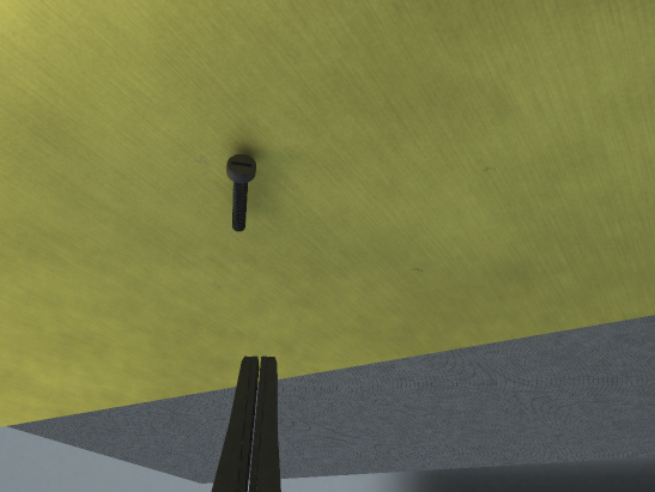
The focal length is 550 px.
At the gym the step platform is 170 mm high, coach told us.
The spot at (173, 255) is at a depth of 186 mm.
